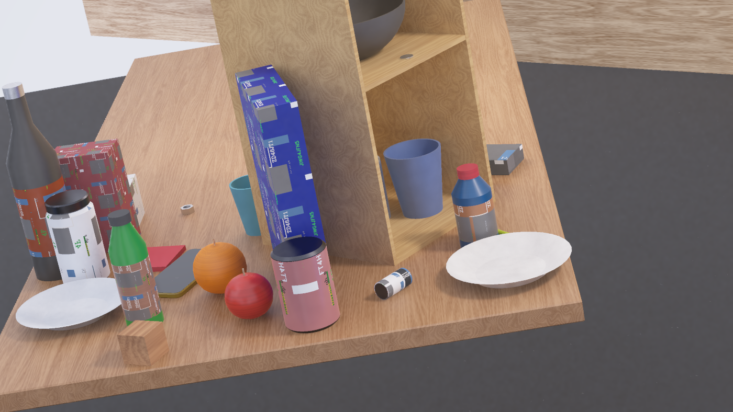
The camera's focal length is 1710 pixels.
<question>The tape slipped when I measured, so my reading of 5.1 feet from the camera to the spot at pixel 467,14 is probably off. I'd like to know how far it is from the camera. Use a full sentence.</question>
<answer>The camera is separated from the spot at pixel 467,14 by 11.8 feet.</answer>
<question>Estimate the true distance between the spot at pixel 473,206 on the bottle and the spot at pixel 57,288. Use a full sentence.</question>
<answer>Going straight from the spot at pixel 473,206 on the bottle to the spot at pixel 57,288 covers 2.1 feet.</answer>
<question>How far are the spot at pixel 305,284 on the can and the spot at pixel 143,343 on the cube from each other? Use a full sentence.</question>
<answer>Going straight from the spot at pixel 305,284 on the can to the spot at pixel 143,343 on the cube covers 0.7 feet.</answer>
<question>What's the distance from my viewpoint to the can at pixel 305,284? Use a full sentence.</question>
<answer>The camera is separated from the can at pixel 305,284 by 7.2 feet.</answer>
